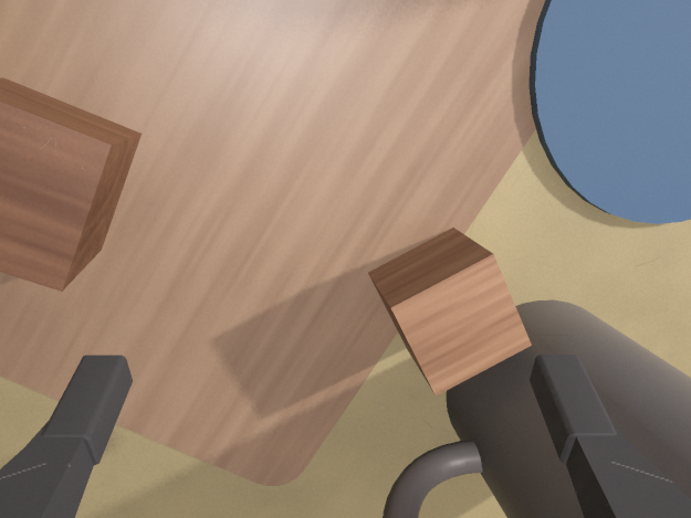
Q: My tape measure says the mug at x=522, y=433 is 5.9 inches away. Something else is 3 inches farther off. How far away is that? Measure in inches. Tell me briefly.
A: Going by the figure you gave, it's 8.9 inches.
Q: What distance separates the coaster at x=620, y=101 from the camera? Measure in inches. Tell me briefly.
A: Along the camera's viewing axis, the coaster at x=620, y=101 is 6.9 inches out.
